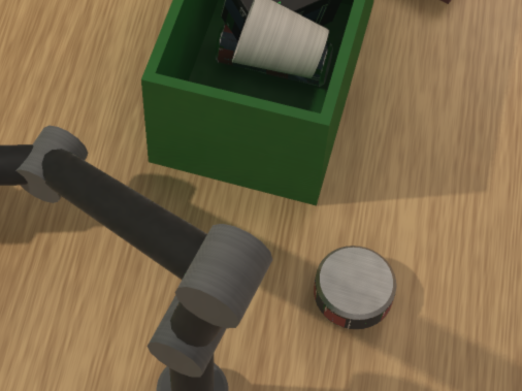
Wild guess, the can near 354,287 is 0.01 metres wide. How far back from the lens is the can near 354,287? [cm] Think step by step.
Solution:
Real span ≈ 8.5 cm
Edge pixels: (314, 287), (395, 287)
Span in the image = 395 − 314 = 81 px
Focal length ≈ 1170 px
Distance = focal length × real span / span in the image = 1170 × 8.5 / 81 = 122.8 cm
